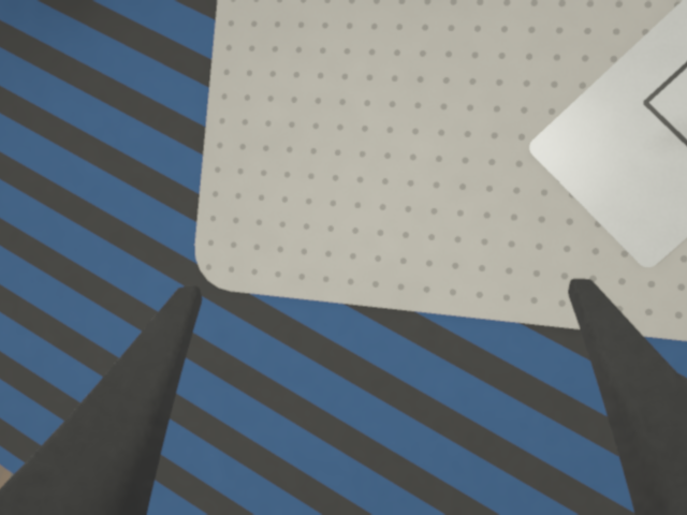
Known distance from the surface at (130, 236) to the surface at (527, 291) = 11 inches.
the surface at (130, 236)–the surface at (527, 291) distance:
11 inches
